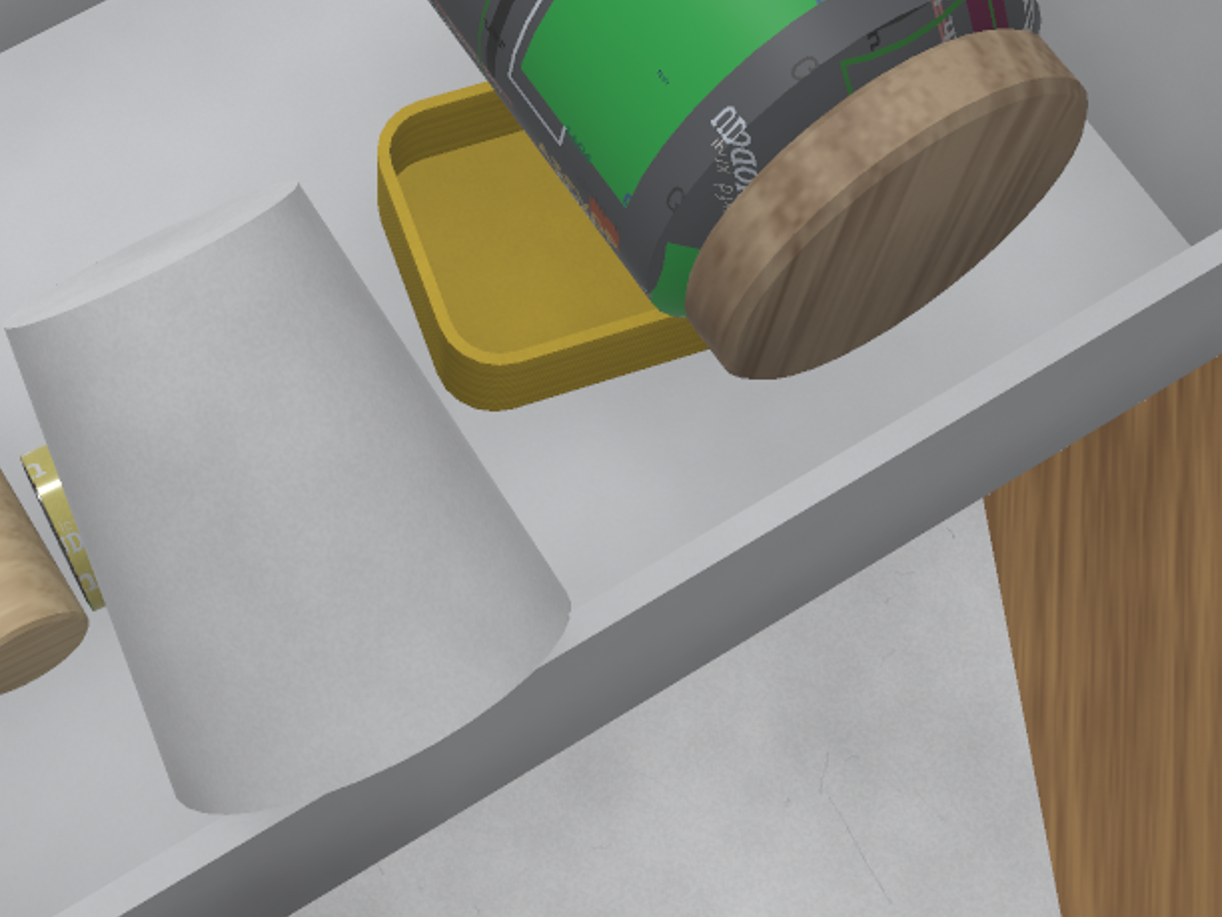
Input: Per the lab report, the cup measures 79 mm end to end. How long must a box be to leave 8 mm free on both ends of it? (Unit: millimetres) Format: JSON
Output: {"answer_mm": 95}
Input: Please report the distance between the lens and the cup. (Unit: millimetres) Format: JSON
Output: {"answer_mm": 273}
